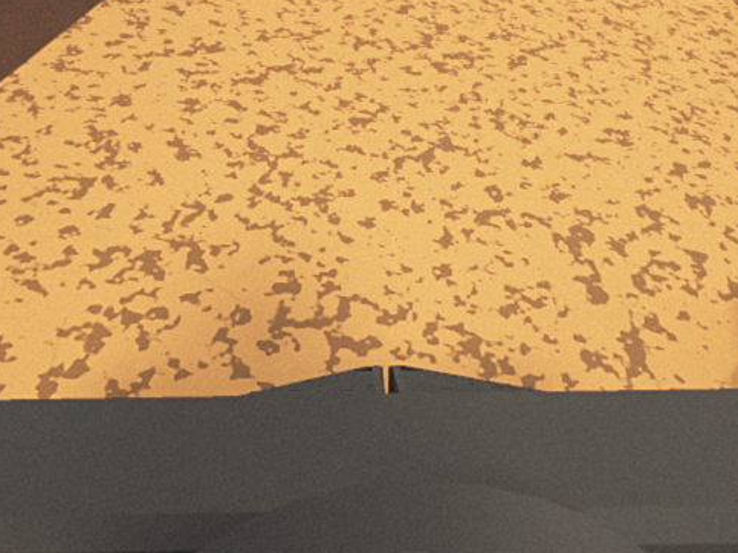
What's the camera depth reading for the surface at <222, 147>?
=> 21.5 centimetres
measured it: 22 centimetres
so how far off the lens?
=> 22 centimetres
